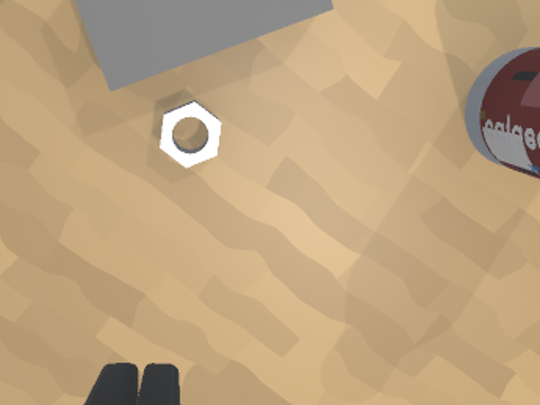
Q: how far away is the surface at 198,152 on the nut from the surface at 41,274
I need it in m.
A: Approximately 0.101 m
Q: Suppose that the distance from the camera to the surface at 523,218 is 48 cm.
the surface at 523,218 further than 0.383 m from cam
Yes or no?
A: Yes
